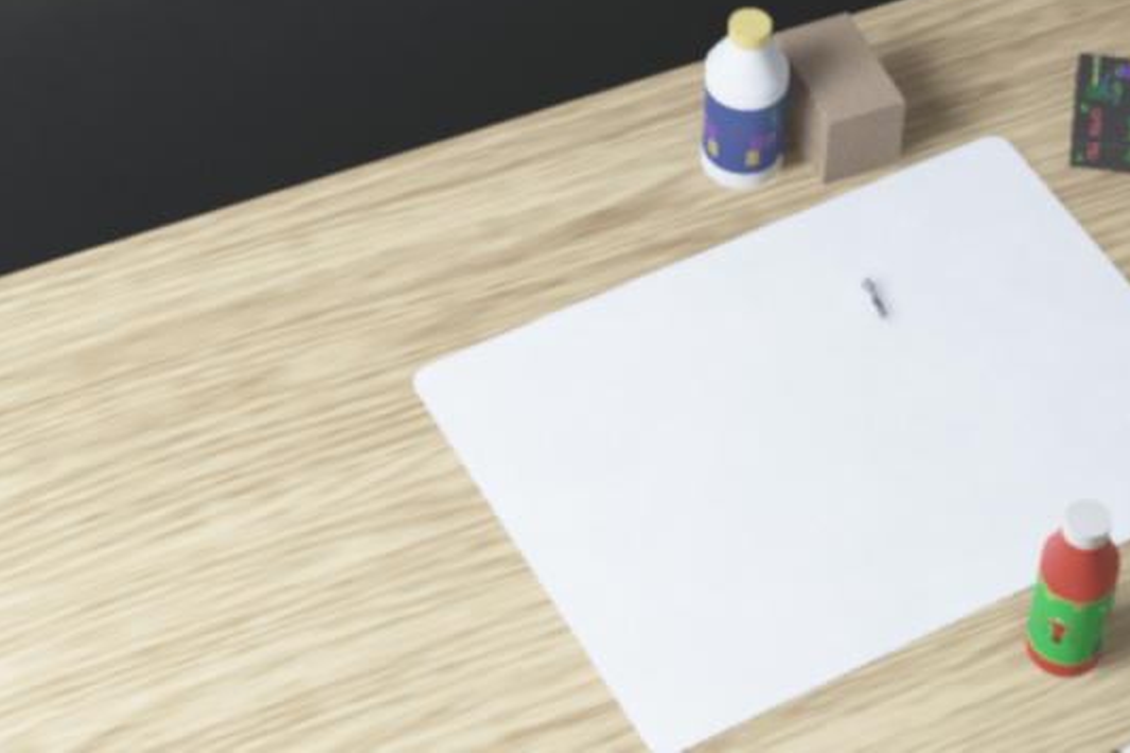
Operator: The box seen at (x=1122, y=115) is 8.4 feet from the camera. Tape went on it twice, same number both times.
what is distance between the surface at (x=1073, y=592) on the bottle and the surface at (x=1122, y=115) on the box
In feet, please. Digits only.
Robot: 1.6
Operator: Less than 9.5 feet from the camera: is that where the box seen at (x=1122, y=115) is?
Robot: yes
